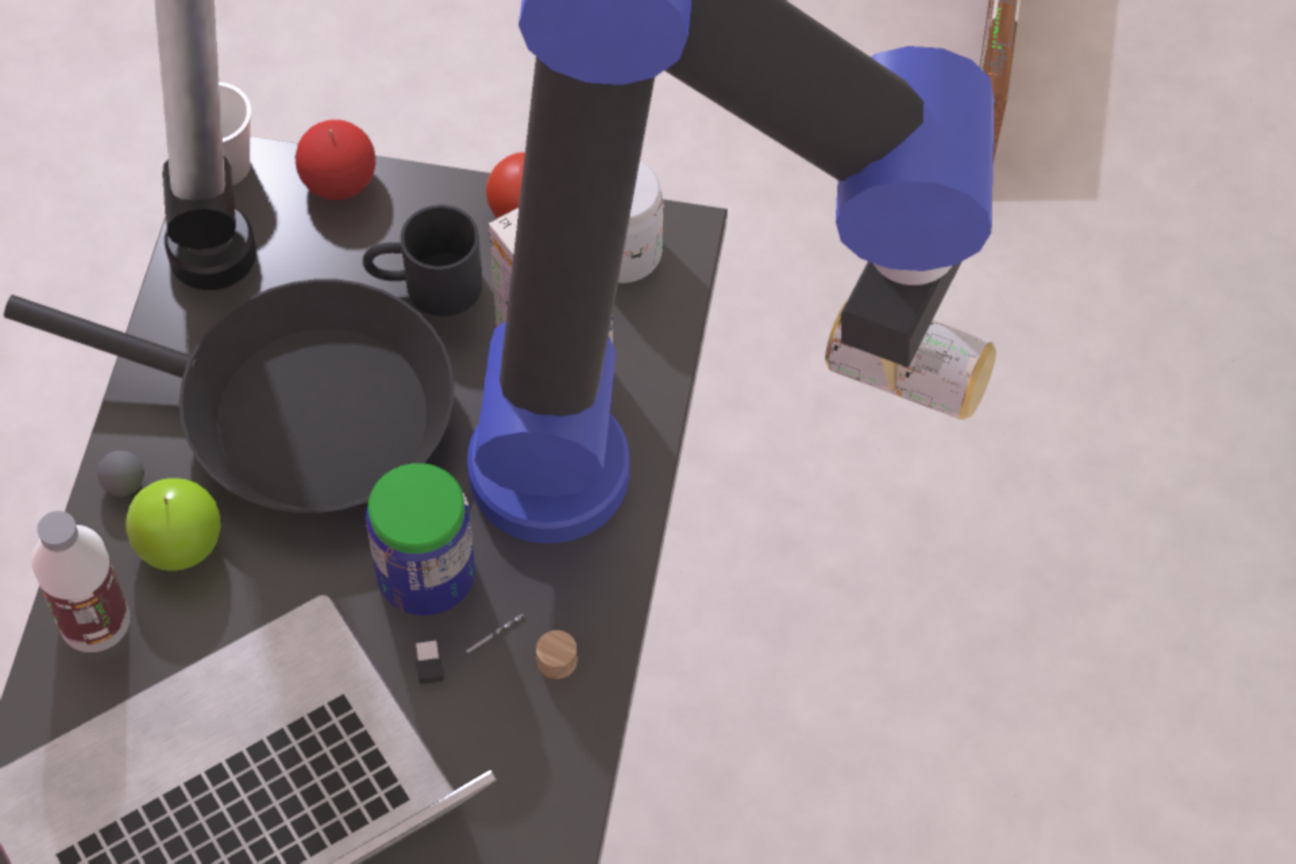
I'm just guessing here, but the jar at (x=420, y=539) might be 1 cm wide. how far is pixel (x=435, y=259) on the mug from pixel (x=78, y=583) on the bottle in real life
It's about 49 cm.
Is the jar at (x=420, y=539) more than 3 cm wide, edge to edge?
Yep
